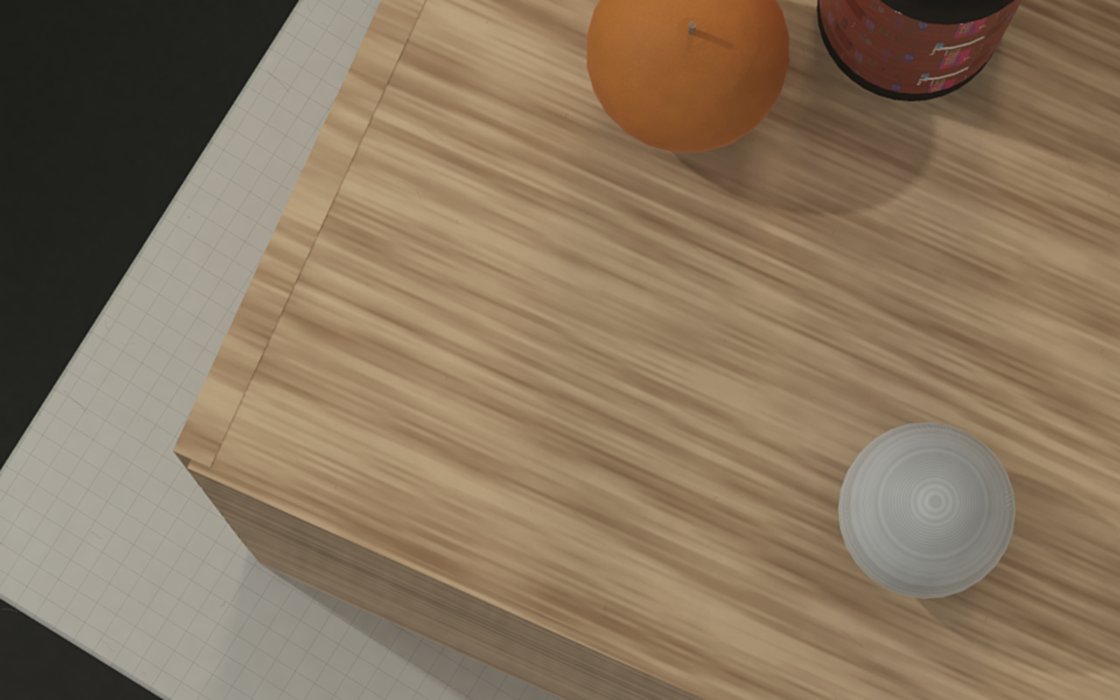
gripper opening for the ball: 0.06 meters.
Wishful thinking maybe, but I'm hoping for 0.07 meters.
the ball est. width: 0.06 meters.
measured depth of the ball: 1.44 meters.
